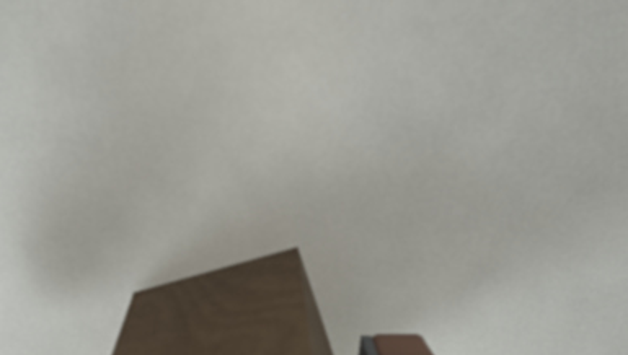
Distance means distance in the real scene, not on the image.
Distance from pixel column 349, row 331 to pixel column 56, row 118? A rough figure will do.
My estimate is 0.07 meters.

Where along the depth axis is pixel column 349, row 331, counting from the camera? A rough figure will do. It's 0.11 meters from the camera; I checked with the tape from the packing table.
0.11 meters from the camera.

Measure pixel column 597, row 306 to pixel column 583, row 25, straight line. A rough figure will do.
It comes to 0.06 meters.

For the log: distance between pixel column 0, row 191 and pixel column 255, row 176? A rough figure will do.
I get 0.05 meters.

